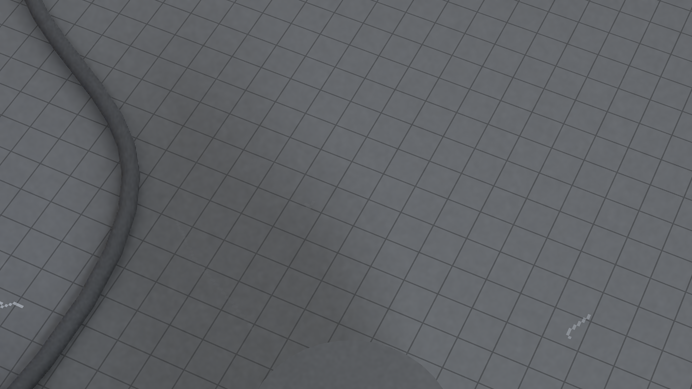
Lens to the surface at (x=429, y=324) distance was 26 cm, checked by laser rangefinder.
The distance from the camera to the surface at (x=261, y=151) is 28.3 cm.
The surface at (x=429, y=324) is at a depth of 26 cm.
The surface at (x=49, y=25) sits 29.8 cm from the camera.
